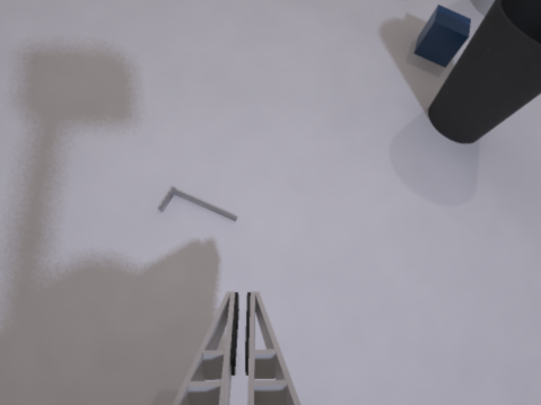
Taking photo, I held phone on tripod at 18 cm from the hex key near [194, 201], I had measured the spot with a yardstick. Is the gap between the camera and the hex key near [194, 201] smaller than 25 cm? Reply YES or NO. YES
